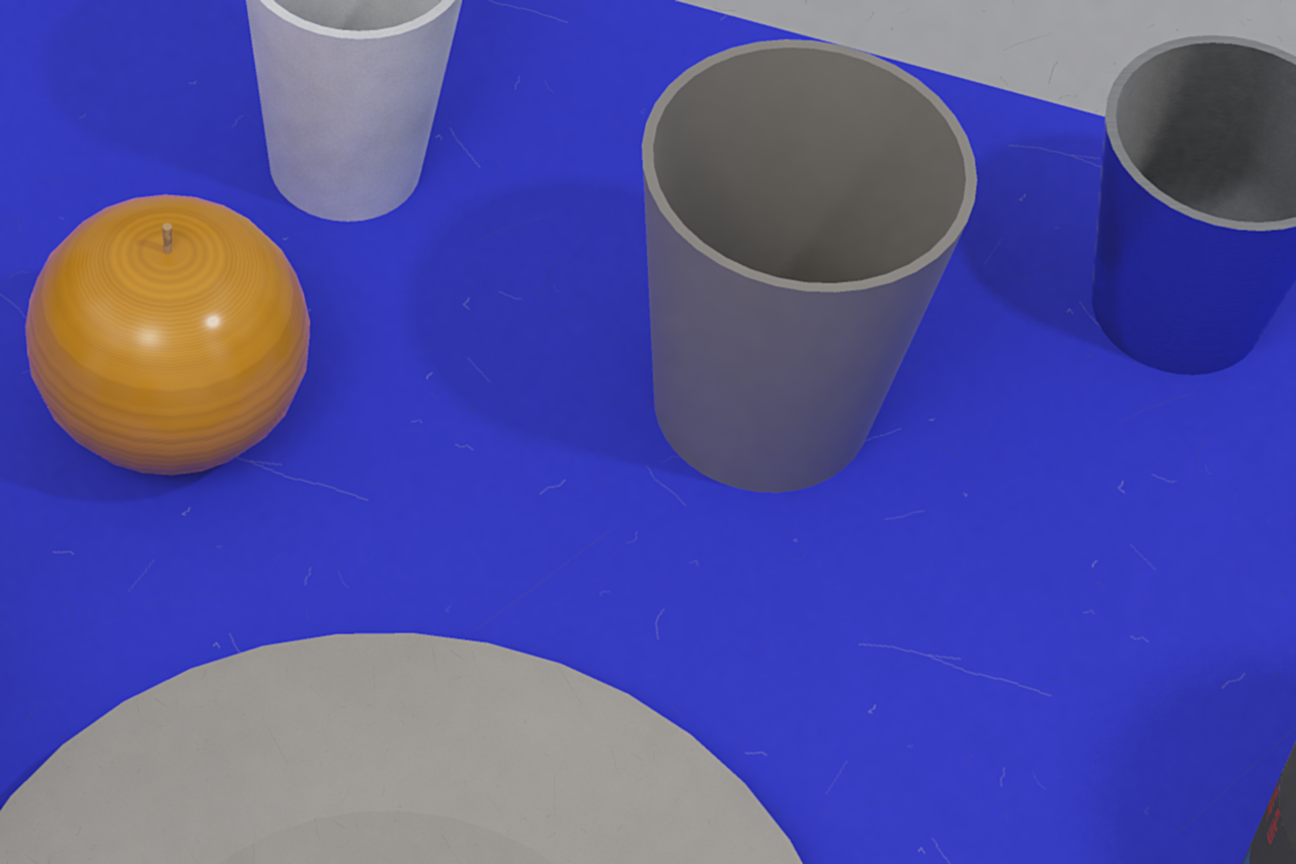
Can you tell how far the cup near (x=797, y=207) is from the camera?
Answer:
106.2cm
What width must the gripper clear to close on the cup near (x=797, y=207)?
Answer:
8.5cm
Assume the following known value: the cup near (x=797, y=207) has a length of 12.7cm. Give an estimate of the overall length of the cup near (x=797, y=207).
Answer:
12.7cm
